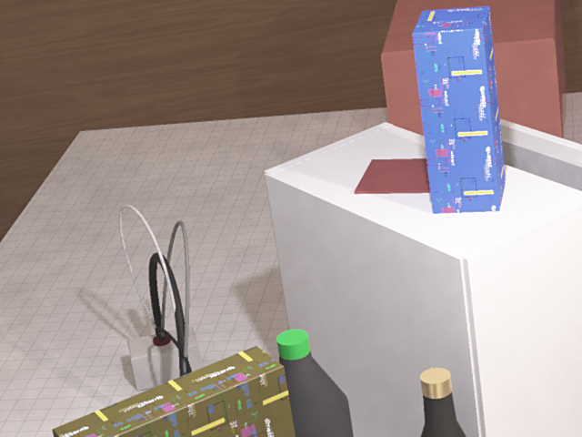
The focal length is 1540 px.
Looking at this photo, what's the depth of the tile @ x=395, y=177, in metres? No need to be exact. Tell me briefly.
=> The camera depth at the tile @ x=395, y=177 is 1.7m.
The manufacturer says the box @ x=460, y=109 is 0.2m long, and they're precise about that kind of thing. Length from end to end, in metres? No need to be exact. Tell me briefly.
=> The longest visible dimension of the box @ x=460, y=109 is 0.2m.
